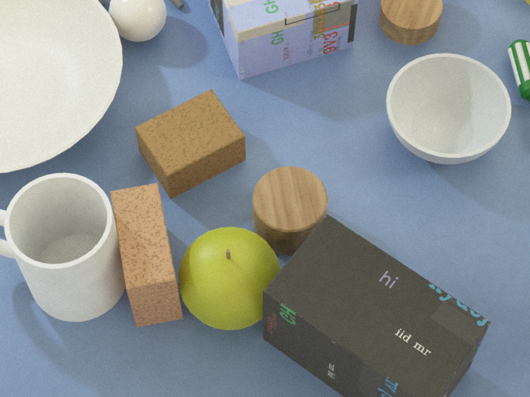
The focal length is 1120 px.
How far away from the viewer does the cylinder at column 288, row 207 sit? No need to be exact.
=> About 74 centimeters
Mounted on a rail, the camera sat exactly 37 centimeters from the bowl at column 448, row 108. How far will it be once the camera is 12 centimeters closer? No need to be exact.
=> 25 centimeters
